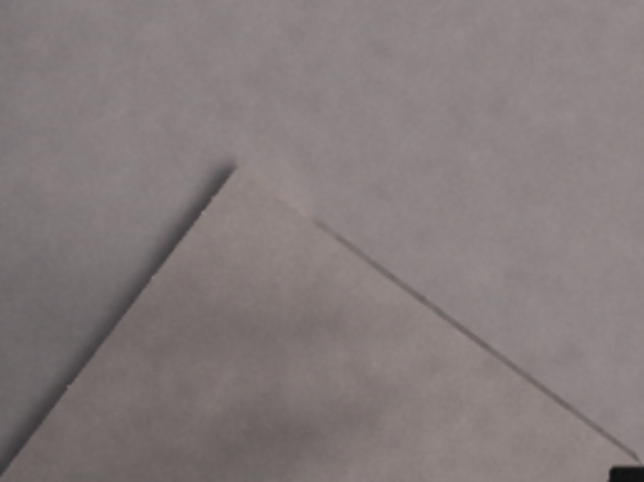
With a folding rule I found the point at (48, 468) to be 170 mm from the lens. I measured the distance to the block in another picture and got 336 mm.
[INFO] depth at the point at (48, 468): 170 mm.
